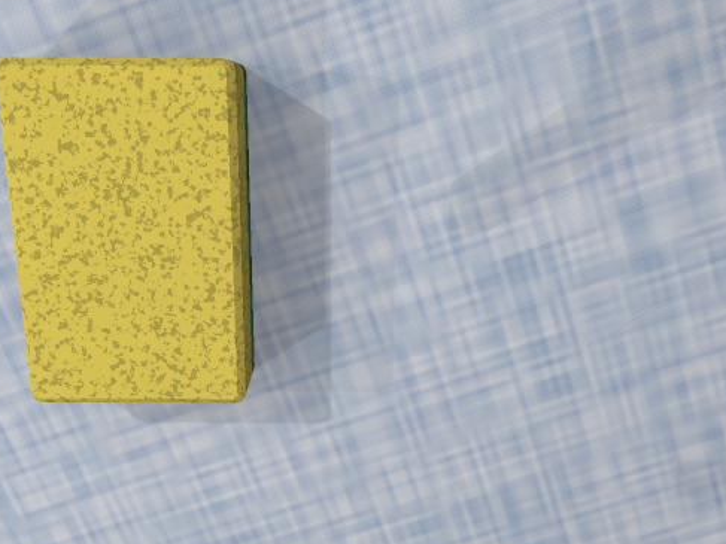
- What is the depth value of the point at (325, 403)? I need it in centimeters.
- approximately 23 centimetres
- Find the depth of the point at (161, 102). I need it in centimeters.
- approximately 18.4 centimetres
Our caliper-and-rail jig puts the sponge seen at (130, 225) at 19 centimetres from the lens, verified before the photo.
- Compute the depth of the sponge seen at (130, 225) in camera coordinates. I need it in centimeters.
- 19 centimetres
